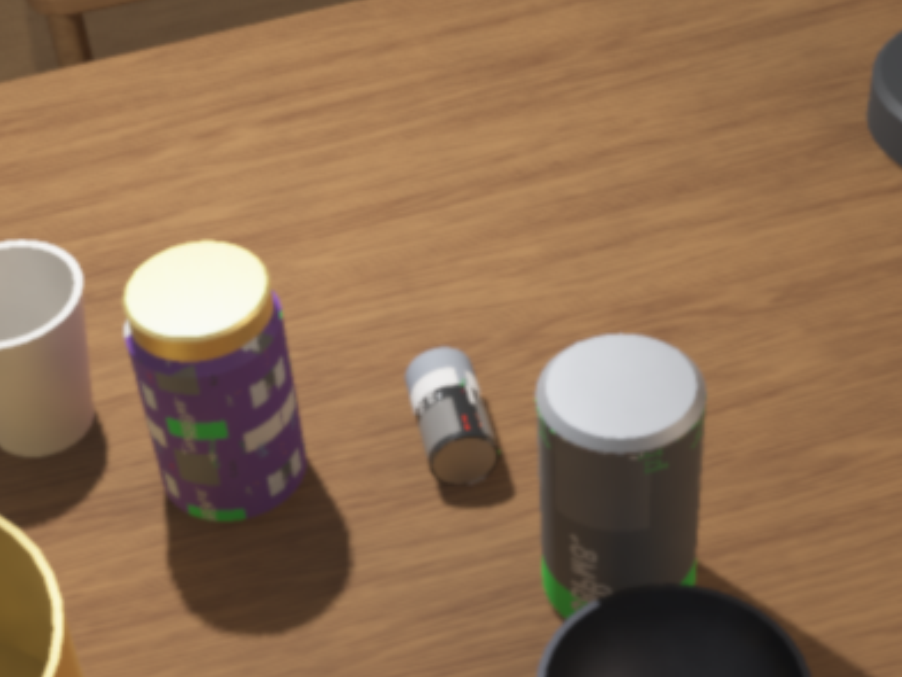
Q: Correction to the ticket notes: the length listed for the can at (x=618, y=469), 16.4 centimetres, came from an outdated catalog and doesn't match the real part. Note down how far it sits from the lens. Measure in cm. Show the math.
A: Real span ≈ 10.3 cm
Edge pixels: (618, 335), (627, 585)
Span in pixels = √((627 - 618)² + (585 - 335)²) = 250 px
Focal length ≈ 1810 px
Depth = focal length × real span / span in pixels = 1810 × 10.3 / 250 = 74.6 cm
